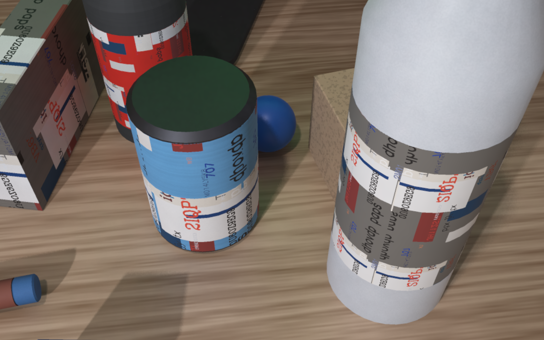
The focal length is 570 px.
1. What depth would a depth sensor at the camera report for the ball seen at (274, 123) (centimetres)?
Roughly 41.3cm.
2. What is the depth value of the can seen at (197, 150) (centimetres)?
Roughly 30.5cm.
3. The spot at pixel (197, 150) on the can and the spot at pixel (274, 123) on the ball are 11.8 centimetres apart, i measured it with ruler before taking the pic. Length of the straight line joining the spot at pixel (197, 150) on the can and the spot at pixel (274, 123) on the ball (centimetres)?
11.8cm.
